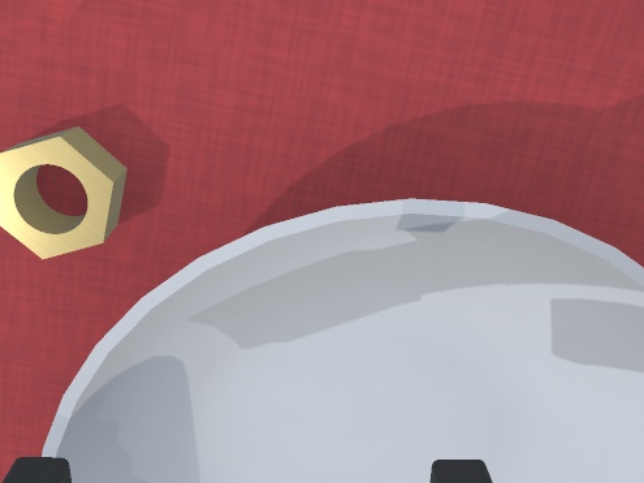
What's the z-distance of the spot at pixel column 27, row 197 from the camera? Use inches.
5.7
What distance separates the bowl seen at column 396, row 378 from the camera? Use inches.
6.7
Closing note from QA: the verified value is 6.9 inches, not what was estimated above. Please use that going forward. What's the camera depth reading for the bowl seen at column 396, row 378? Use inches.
6.9
